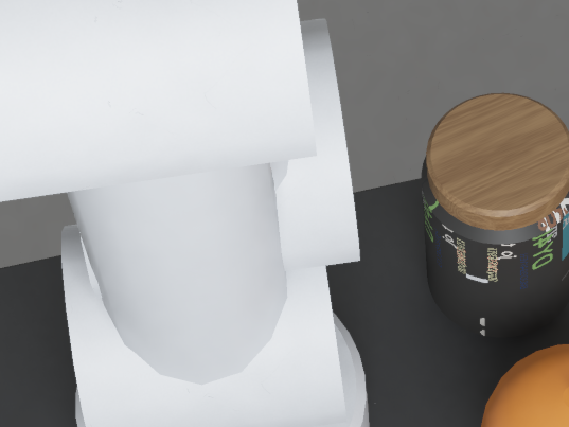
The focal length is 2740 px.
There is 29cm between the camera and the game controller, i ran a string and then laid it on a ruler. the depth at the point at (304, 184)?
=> 105.8cm
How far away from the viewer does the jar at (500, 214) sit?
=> 116.4cm
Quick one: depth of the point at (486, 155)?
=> 117.8cm
